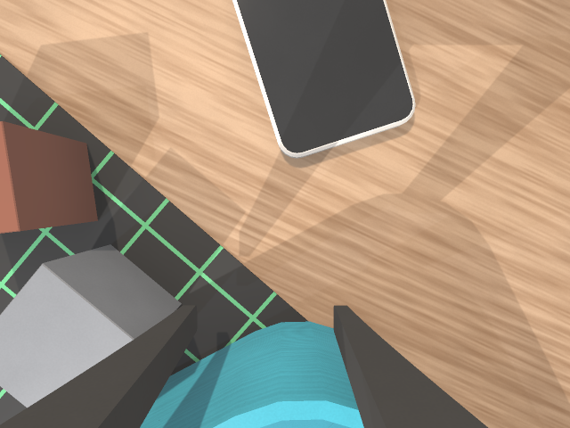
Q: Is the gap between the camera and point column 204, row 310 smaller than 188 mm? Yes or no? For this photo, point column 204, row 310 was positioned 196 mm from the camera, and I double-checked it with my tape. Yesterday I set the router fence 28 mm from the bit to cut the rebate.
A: No.
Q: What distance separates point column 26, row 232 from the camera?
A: 194 mm.
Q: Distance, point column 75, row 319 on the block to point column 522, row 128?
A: 254 mm.
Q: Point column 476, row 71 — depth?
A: 189 mm.
